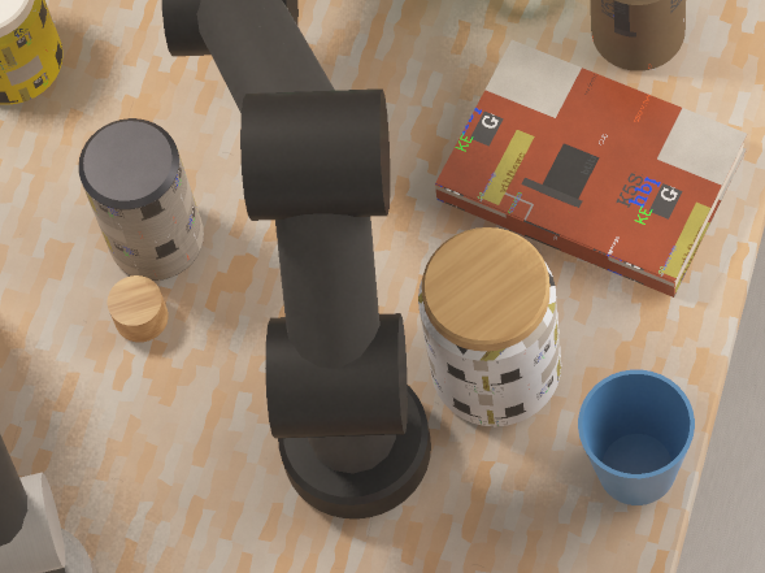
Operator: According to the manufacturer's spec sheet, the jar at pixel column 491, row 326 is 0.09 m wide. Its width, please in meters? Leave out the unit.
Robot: 0.09
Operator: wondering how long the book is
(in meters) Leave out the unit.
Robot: 0.19
